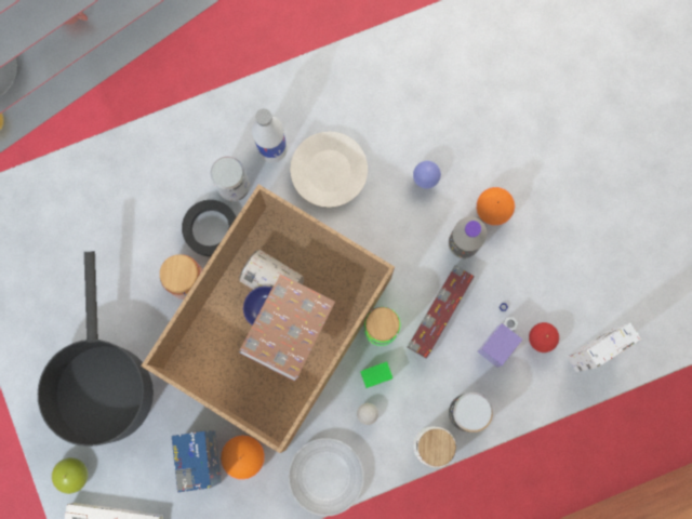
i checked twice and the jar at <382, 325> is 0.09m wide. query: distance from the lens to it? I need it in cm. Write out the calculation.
Actual span ≈ 9.0 cm (your figure)
Edge pixels: (364, 326), (399, 326)
Span in the image = 399 − 364 = 35 px
Focal length ≈ 1040 px
Depth = focal length × actual span / span in the image = 1040 × 9.0 / 35 = 267.4 cm
